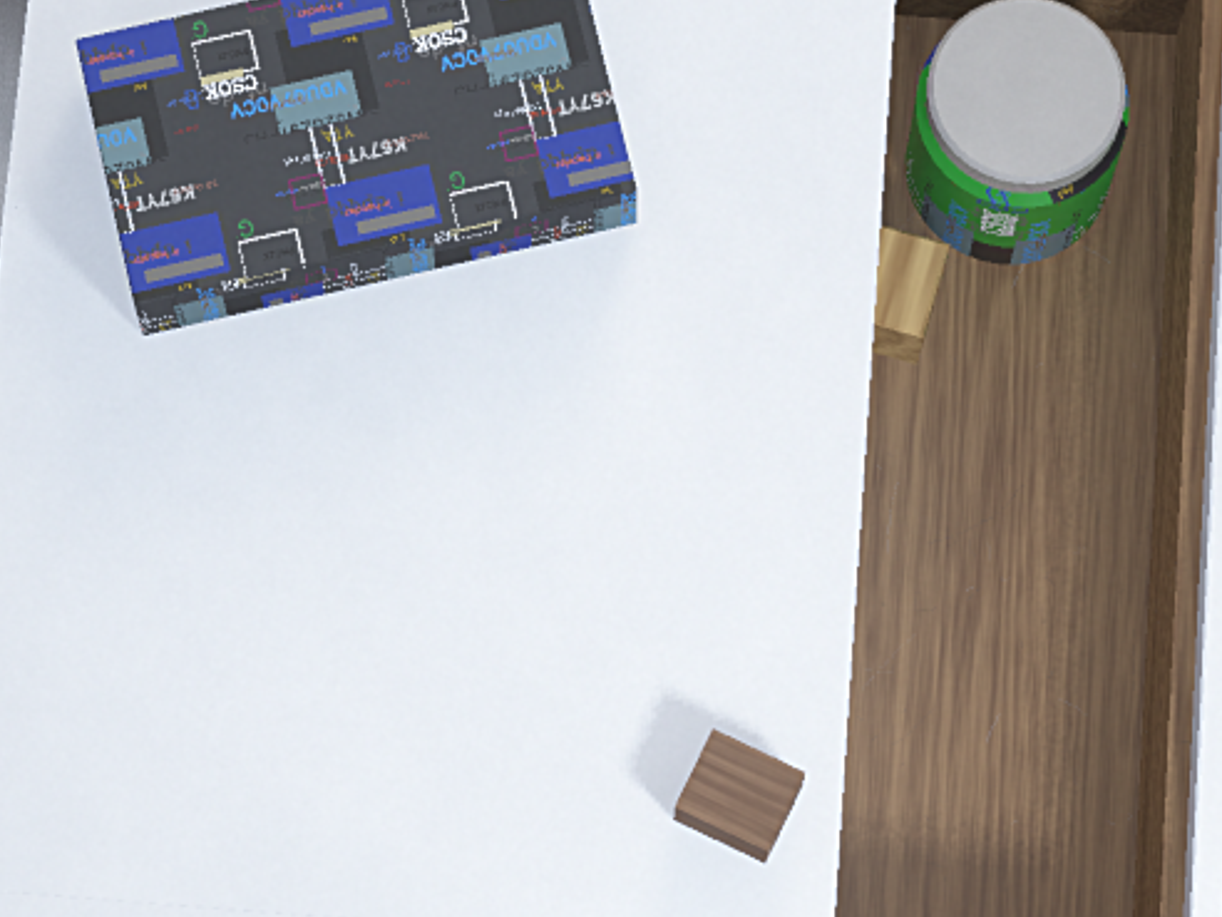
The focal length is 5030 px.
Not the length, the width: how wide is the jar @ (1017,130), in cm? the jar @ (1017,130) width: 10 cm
10 centimeters
